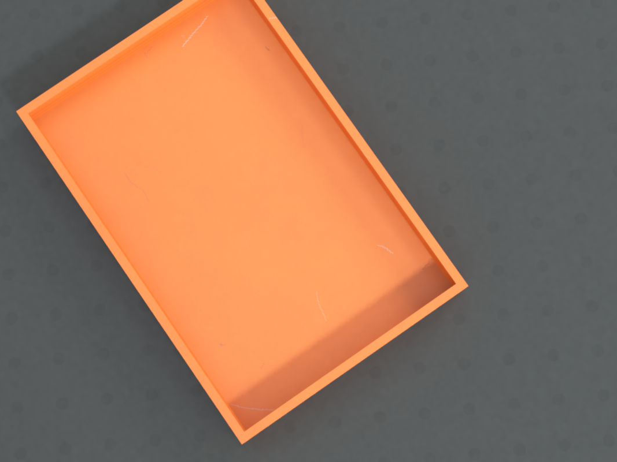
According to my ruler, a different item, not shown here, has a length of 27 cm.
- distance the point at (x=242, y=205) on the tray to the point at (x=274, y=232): 1.1 cm
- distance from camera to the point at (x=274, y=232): 32.6 cm
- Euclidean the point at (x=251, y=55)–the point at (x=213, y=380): 8.6 cm
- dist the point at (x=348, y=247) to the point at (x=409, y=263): 1.6 cm
